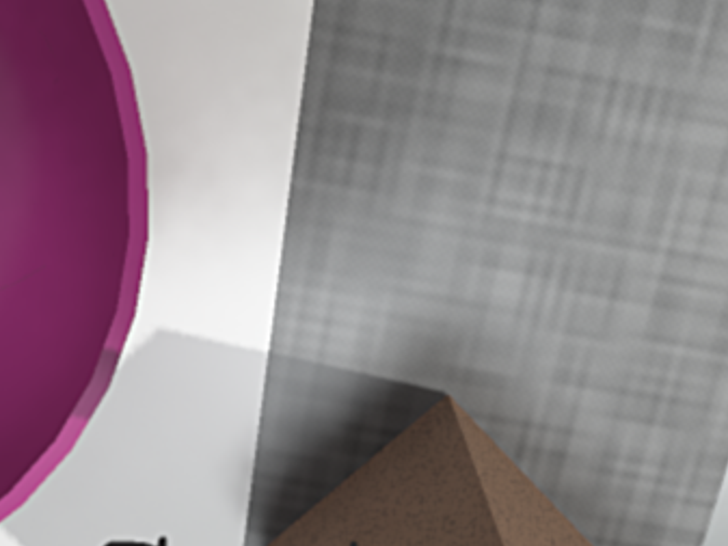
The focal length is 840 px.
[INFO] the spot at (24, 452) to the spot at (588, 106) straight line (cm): 12
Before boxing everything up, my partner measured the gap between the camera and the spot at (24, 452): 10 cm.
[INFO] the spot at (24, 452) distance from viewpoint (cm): 10
